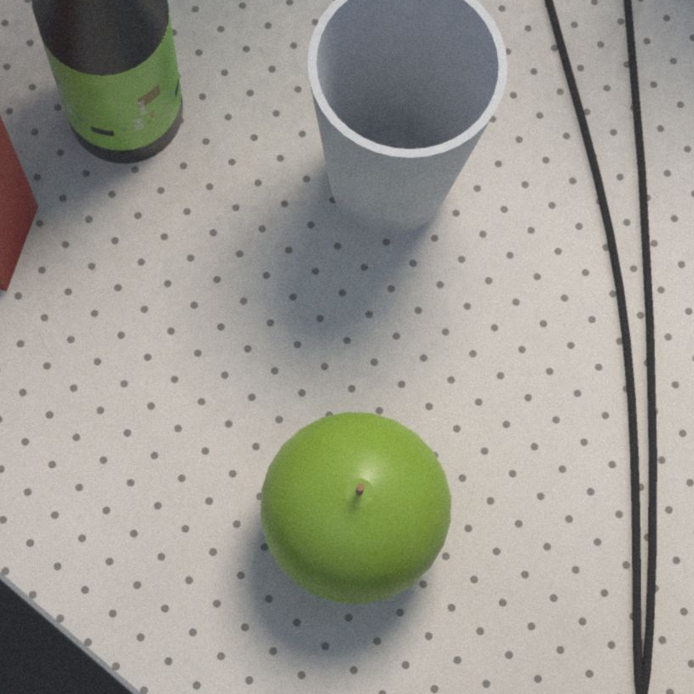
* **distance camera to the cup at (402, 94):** 26.2in.
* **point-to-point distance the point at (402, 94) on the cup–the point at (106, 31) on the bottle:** 5.3in.
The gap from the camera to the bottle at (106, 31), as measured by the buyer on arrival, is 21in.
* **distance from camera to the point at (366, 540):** 21.4in.
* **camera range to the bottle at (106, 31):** 21in.
